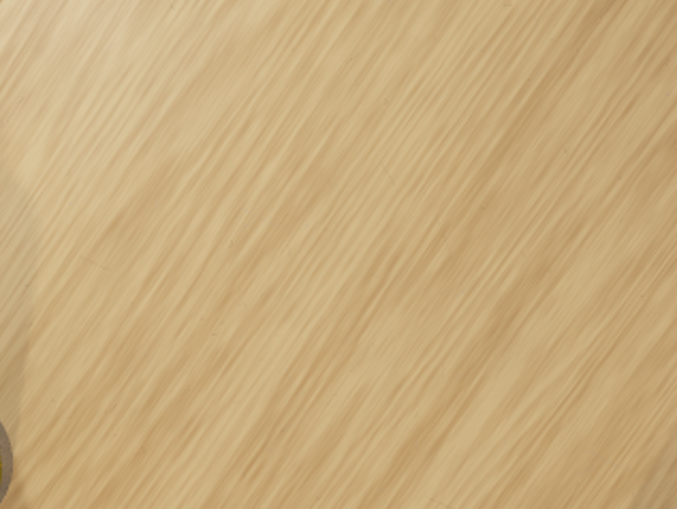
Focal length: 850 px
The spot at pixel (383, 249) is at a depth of 38.1 cm.
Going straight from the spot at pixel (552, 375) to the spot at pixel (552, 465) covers 4.1 cm.
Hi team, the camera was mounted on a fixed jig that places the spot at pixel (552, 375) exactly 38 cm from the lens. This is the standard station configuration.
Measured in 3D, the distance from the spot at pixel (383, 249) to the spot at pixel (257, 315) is 6.3 cm.
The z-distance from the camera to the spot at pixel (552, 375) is 38 cm.
